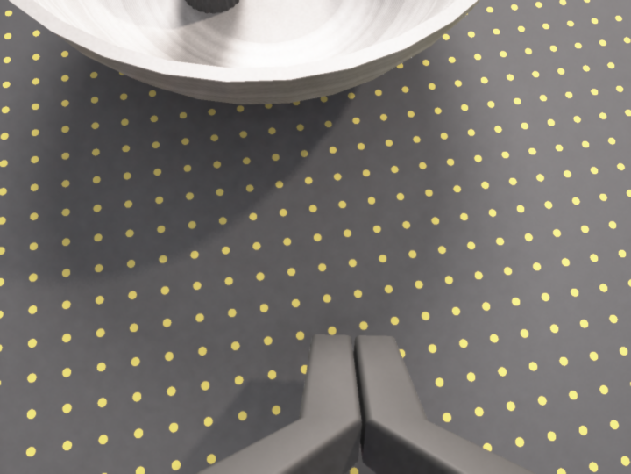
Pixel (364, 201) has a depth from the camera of 4.5 in.
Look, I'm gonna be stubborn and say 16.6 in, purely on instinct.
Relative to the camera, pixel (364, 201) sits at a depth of 4.5 in.
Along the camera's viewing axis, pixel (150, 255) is 4.3 in out.
